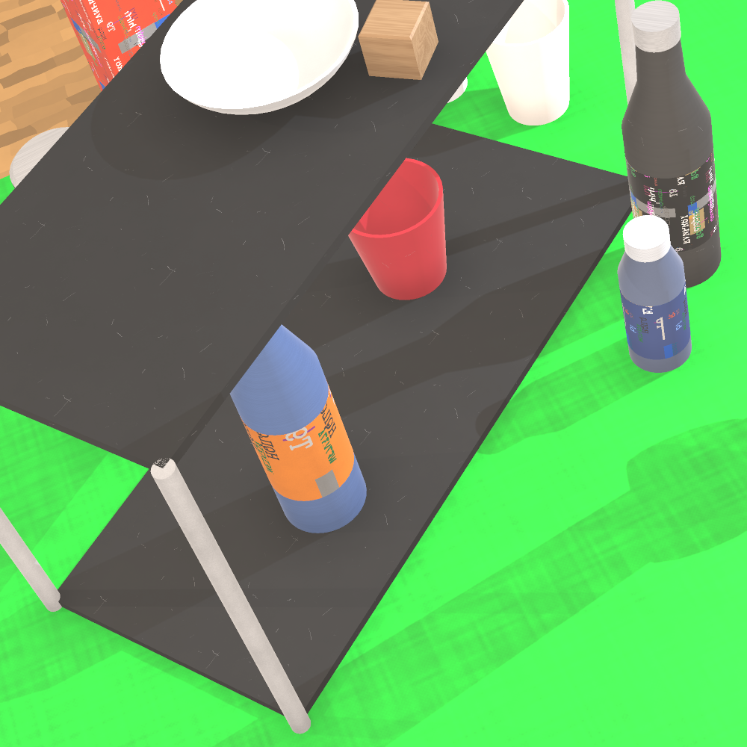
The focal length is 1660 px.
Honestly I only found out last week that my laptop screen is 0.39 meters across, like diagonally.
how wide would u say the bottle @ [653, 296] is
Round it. 0.04 meters
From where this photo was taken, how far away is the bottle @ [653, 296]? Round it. 1.11 meters
